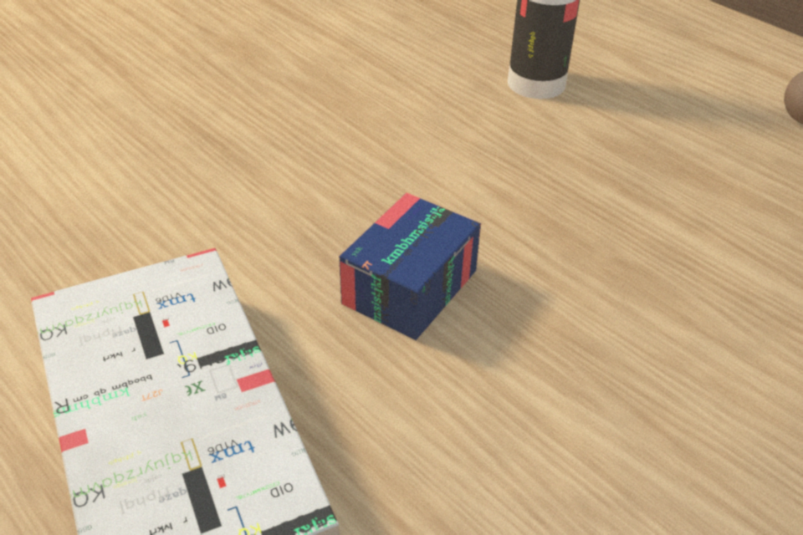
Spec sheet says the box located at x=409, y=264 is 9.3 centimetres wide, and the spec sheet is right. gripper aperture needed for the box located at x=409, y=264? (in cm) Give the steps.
Physical size = 9.3 cm (given)
So the width is 9.3 cm.
